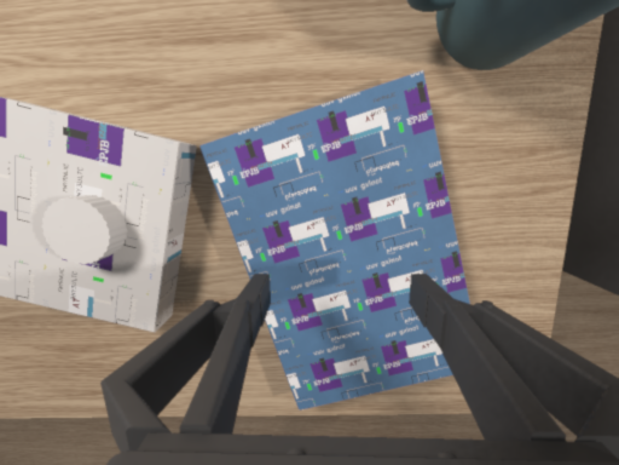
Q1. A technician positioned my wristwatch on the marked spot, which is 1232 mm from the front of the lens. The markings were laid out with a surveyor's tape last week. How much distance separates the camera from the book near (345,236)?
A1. 218 mm.

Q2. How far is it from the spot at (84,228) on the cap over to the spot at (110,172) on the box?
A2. 43 mm.

